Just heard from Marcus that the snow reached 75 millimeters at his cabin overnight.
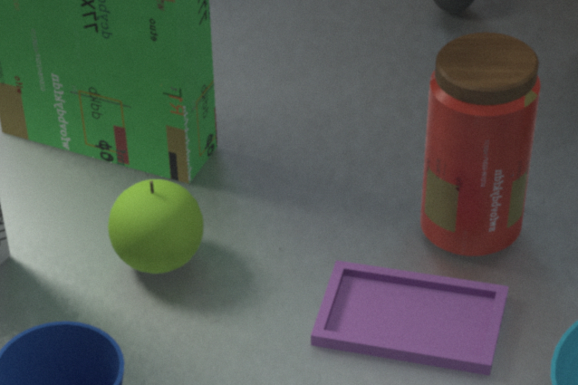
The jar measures 73 millimeters across.
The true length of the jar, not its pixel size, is 163 millimeters.
